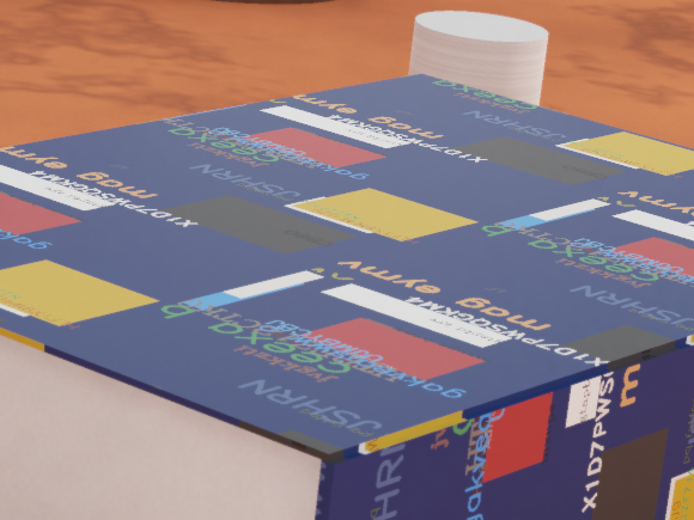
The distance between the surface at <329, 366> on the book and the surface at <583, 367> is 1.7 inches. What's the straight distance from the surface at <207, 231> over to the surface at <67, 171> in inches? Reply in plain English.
It comes to 1.6 inches.
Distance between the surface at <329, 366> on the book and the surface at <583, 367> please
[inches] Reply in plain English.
Straight line: 1.7 inches.
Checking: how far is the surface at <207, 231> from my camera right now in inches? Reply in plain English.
20.5 inches.
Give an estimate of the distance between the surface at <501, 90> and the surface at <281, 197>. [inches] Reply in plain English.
It comes to 9 inches.
